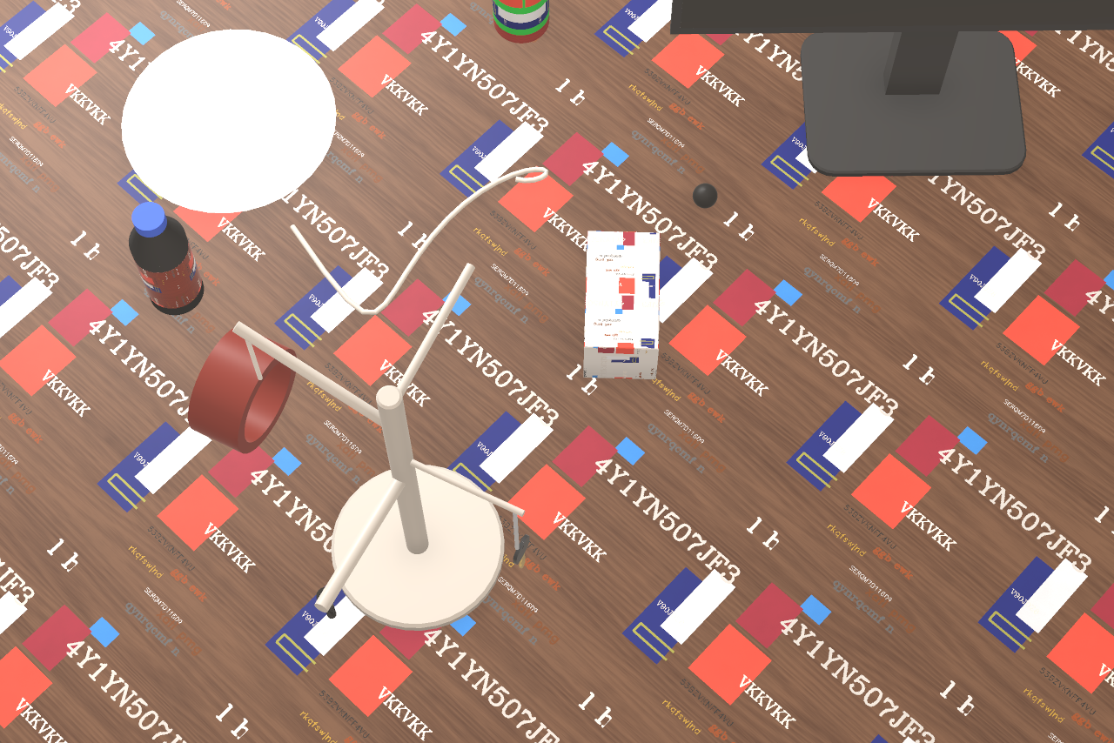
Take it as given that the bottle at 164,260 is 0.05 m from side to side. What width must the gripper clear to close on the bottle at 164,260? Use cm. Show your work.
True size = 5.0 cm (given)
There's nothing to calculate: the width is 5.0 cm.
